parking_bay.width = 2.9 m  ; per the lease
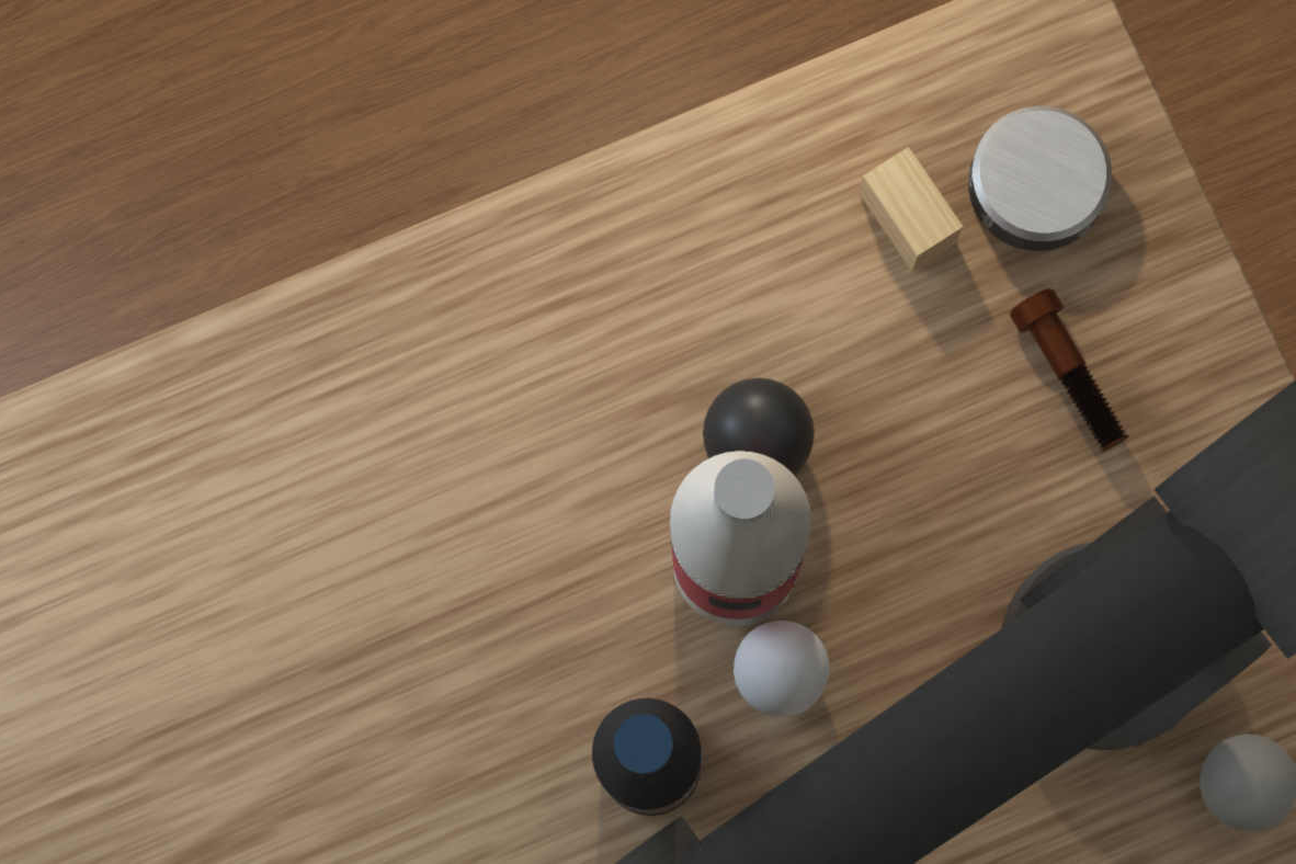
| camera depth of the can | 1.6 m |
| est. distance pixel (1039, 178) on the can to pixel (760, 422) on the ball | 0.2 m |
